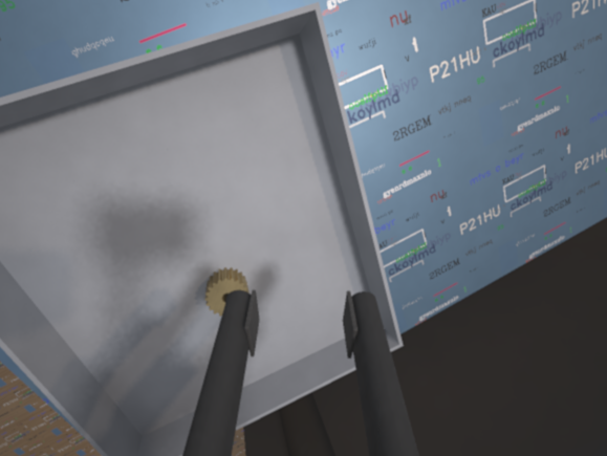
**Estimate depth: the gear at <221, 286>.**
8.6 inches

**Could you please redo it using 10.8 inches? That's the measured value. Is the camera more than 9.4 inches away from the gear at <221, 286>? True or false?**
true

